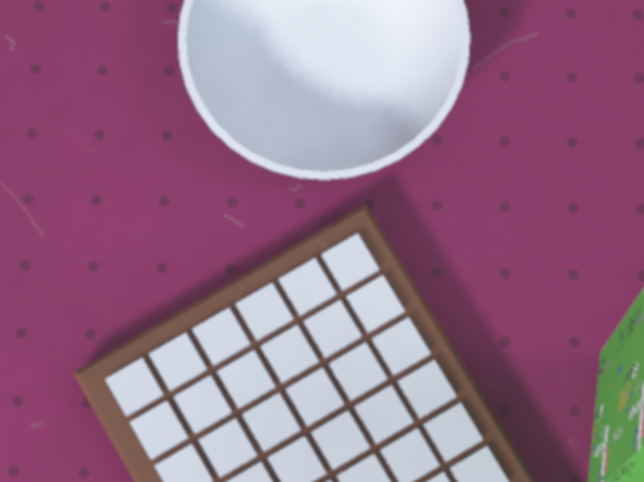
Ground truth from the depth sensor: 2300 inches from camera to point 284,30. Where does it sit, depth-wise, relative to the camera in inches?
That 2300 inches doesn't fit this picture. I'd estimate 34.1 inches.
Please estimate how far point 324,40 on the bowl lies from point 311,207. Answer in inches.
approx. 2.7 inches
